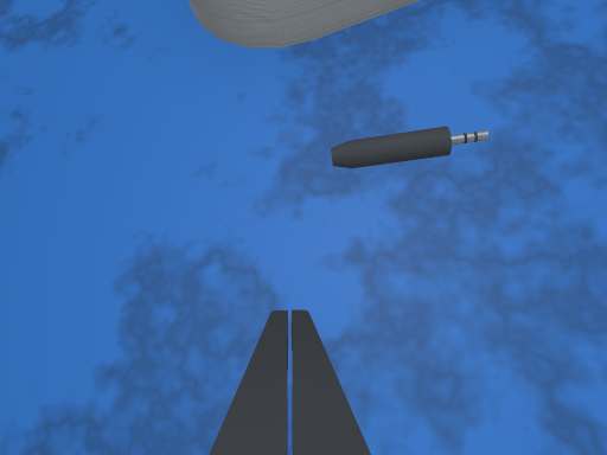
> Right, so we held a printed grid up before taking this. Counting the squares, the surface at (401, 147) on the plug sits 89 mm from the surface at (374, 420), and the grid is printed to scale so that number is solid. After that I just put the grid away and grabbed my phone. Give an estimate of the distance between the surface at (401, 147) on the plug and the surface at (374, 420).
89 mm
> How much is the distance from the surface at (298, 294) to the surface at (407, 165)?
62 mm
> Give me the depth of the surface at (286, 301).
130 mm
